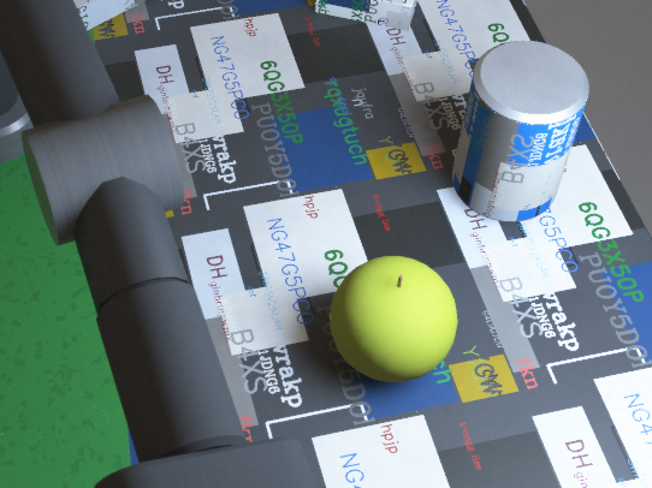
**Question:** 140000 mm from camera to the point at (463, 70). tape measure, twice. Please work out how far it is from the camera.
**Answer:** Roughly 975 mm. The 140000 mm figure must have the wrong number or unit.

